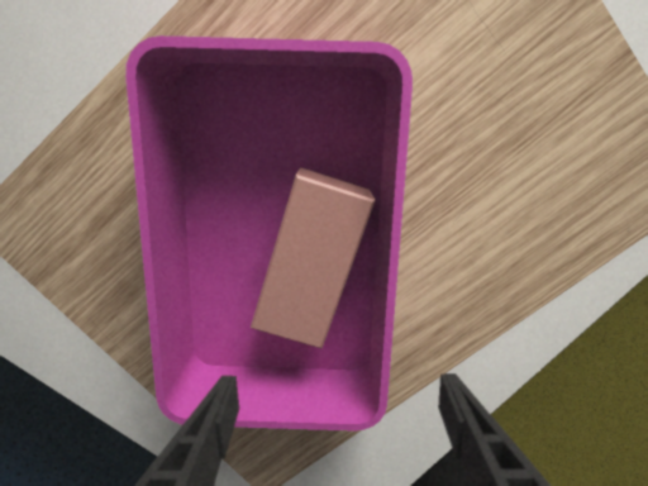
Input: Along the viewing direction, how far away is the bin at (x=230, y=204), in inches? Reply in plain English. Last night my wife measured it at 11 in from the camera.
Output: 11 in.
